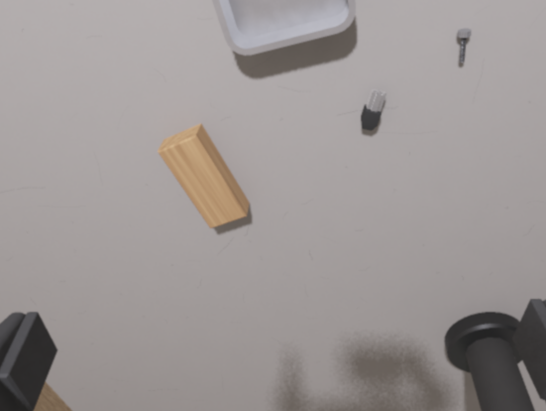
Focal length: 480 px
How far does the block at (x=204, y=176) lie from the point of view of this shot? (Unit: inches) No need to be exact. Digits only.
17

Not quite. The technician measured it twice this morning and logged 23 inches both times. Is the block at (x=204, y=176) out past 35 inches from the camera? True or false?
false

